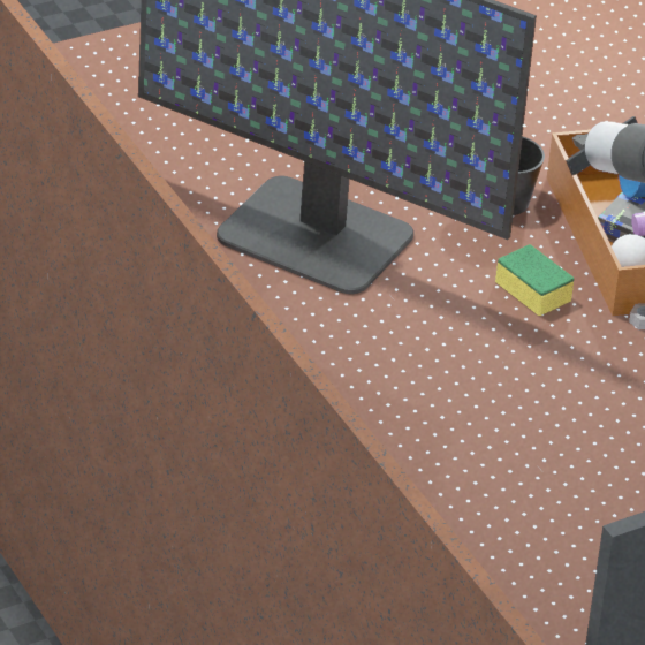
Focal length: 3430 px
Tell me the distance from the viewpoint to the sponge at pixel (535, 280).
438 centimeters
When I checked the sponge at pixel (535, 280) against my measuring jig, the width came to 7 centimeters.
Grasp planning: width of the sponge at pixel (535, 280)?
7 centimeters
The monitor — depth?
454 centimeters
